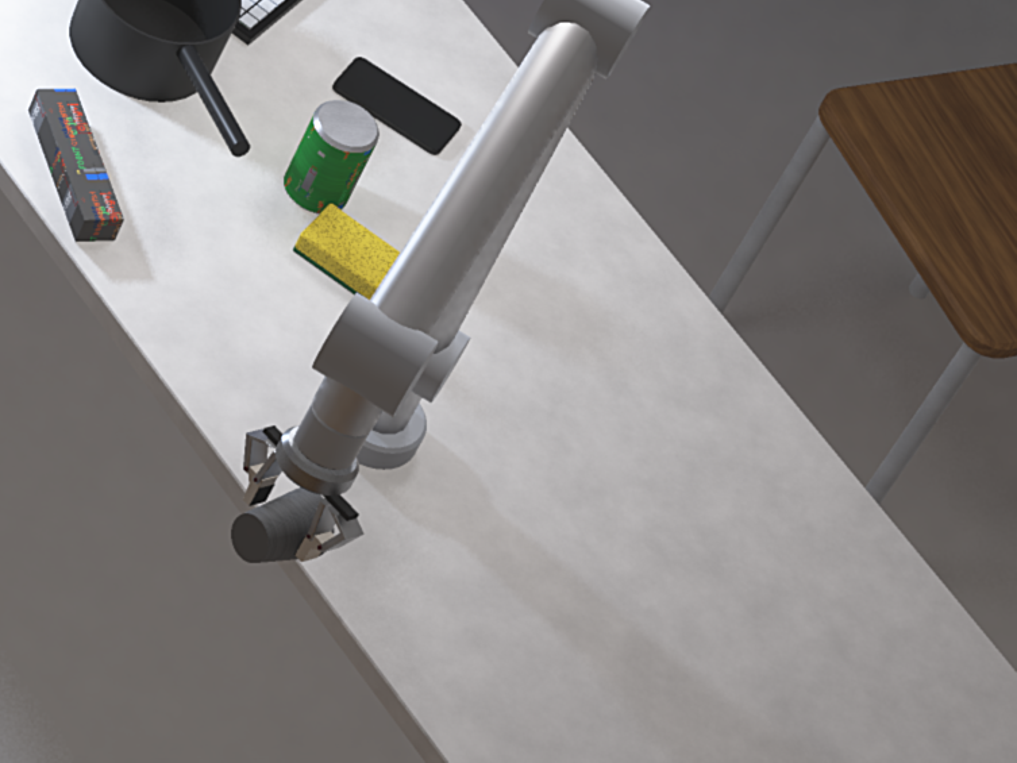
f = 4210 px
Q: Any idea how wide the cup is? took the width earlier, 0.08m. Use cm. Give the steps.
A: True size: about 8.0 cm, as given
So the width is 8.0 cm.
